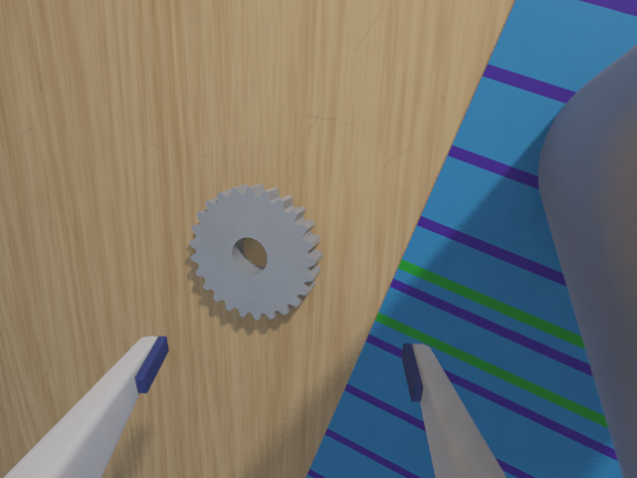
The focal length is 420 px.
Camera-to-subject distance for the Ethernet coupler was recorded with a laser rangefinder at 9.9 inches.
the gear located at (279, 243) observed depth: 5.8 inches.
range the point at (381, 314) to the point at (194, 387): 3.8 inches.
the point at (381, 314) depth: 5.9 inches.
